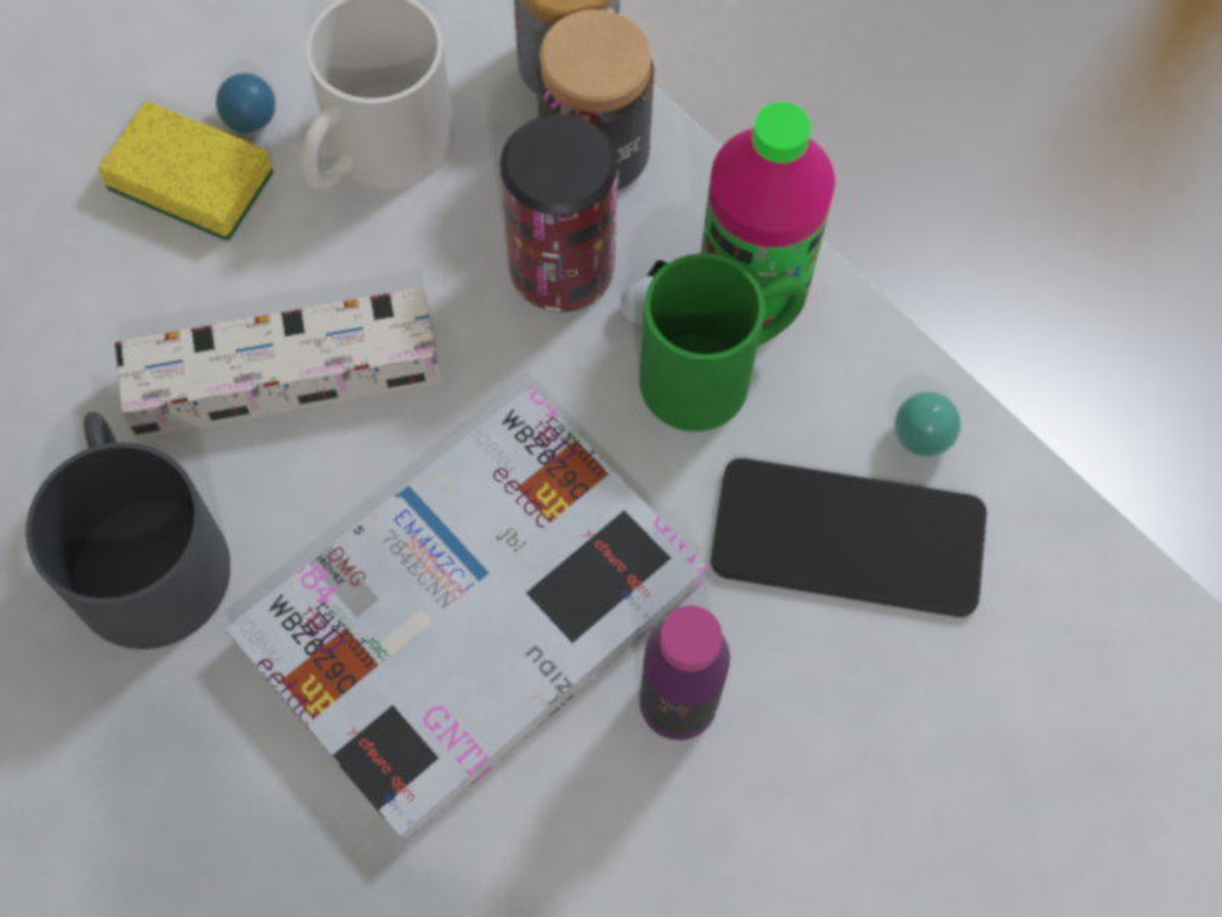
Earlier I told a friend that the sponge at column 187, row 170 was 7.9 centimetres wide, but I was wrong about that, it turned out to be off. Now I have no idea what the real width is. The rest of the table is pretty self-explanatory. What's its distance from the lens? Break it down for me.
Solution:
Actual span ≈ 6.3 cm
Endpoints: (166, 215), (205, 124)
Span in the image = √((205 − 166)² + (215 − 124)²) = 99 px
Focal length ≈ 1650 px
Distance = focal length × actual span ÷ span in the image = 1650 × 6.3 ÷ 99 = 105.0 cm
